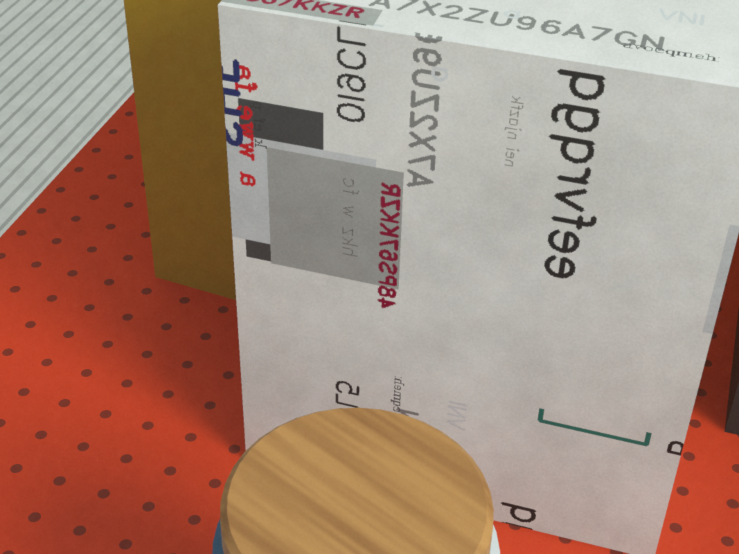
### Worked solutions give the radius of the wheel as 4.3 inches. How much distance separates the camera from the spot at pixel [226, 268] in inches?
23.1 inches.

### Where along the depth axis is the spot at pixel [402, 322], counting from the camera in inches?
17.6 inches.

